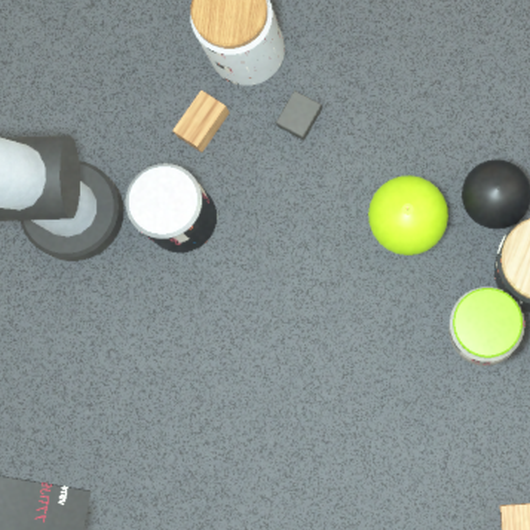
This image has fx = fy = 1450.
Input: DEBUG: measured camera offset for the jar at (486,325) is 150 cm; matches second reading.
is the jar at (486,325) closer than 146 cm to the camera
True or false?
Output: False
